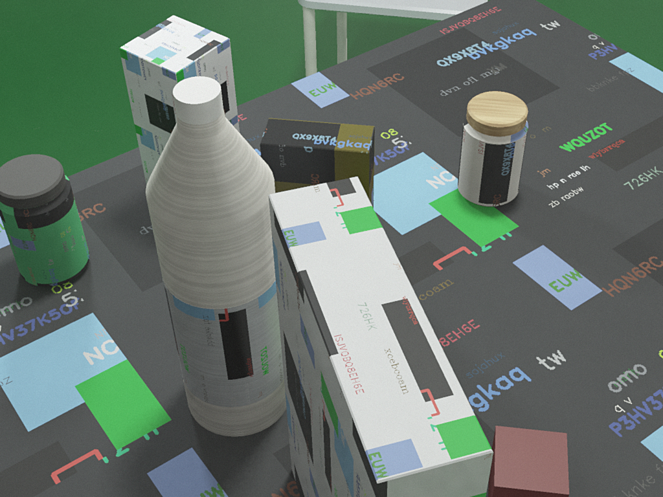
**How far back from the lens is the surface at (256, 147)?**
42 inches

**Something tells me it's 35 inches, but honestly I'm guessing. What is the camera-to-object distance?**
42 inches

